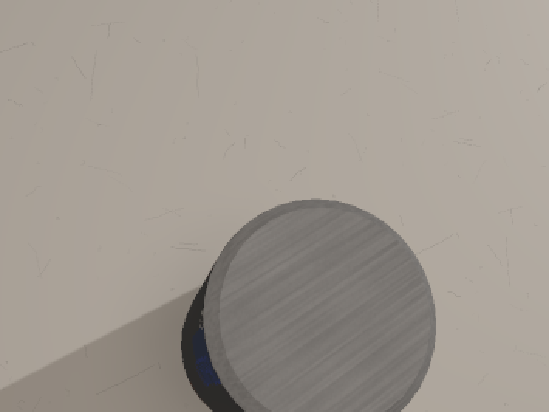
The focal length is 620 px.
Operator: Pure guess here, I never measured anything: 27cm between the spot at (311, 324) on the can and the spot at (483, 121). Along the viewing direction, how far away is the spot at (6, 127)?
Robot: ~29.4cm
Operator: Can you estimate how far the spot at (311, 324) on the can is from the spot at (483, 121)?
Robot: ~21.5cm
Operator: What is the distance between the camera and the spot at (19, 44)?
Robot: ~30.7cm
